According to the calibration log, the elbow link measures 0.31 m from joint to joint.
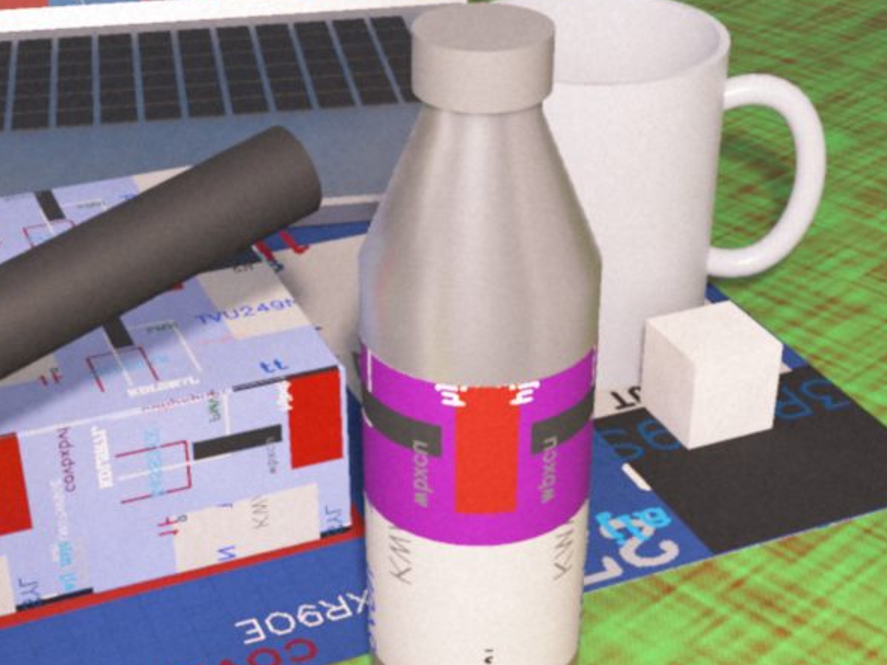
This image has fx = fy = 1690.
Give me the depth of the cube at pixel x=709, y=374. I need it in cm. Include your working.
True span ≈ 4.5 cm
Opposite edges: (642, 389), (779, 359)
Span in pixels = sqrt((779 - 642)^2 + (389 - 359)^2) = 140 px
Distance from the camera = focal length * true span / span in pixels = 1690 * 4.5 / 140 = 54.3 cm
